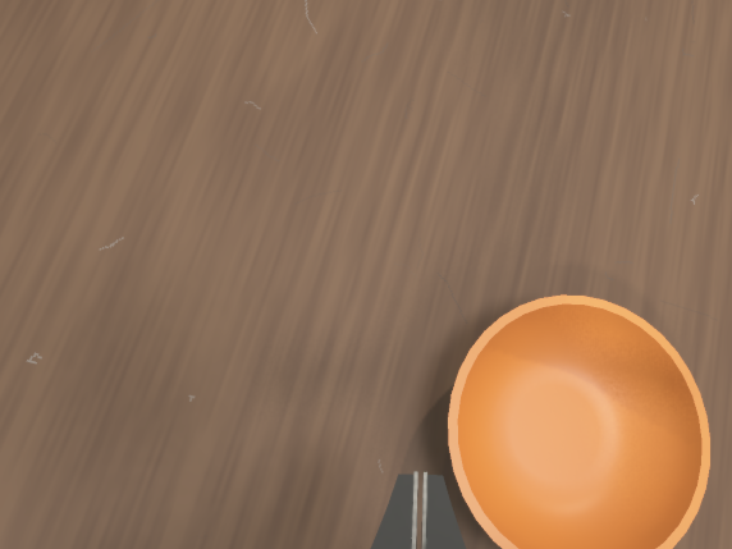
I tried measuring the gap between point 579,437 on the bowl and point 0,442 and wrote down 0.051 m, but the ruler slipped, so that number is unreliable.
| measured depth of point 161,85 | 0.238 m |
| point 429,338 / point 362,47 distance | 0.119 m |
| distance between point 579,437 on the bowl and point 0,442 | 0.185 m |
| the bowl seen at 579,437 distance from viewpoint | 0.215 m |
